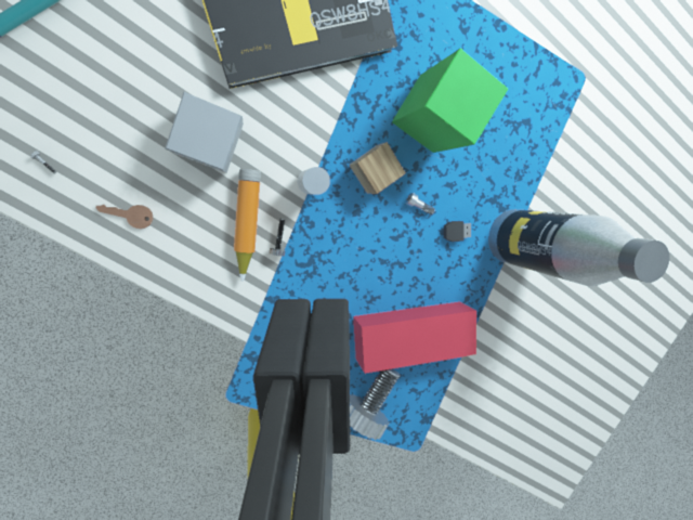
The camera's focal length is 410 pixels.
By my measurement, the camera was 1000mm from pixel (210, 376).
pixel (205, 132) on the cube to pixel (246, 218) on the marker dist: 75mm
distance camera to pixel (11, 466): 932mm
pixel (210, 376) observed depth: 1000mm
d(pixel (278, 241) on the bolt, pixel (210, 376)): 754mm
